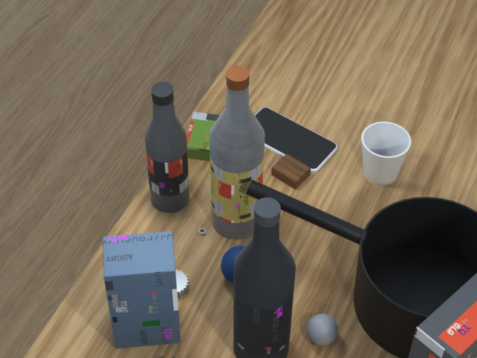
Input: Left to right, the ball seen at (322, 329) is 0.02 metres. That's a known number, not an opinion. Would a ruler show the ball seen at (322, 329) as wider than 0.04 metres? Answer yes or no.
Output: no
